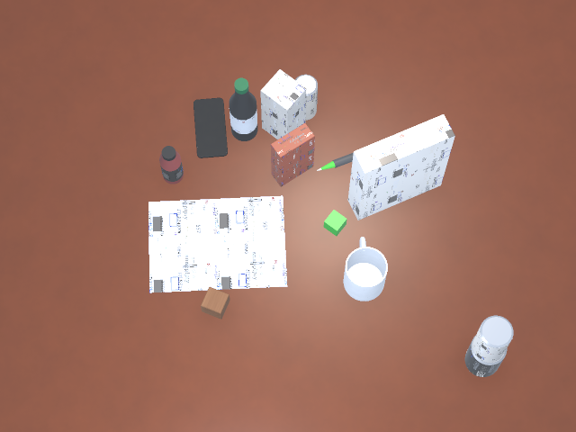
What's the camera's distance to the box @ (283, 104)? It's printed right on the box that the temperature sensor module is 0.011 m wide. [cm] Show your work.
Actual size ≈ 9.5 cm
Edges: (261, 104), (305, 104)
Apparent size = 305 - 261 = 44 px
Focal length ≈ 1380 px
Distance = focal length * actual size / apparent size = 1380 * 9.5 / 44 = 298.0 cm
